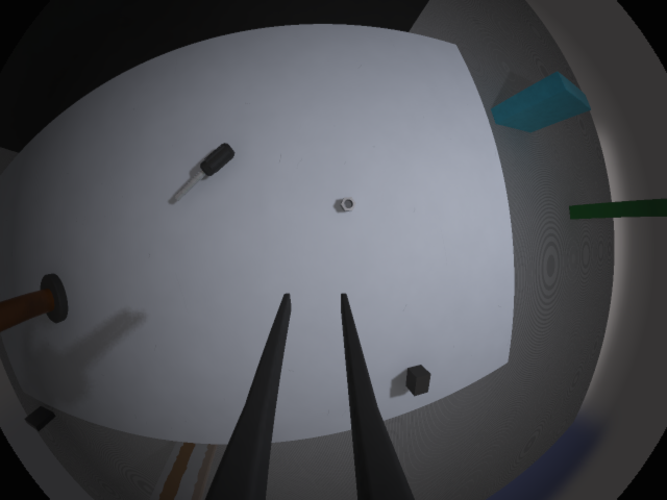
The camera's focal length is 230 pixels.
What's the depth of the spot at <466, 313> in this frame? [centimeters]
32.1
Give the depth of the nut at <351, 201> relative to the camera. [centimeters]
27.7
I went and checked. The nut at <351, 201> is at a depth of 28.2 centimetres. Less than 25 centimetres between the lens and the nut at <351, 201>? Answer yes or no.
no
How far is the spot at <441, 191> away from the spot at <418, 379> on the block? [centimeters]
27.3
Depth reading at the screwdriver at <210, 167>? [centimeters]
23.8
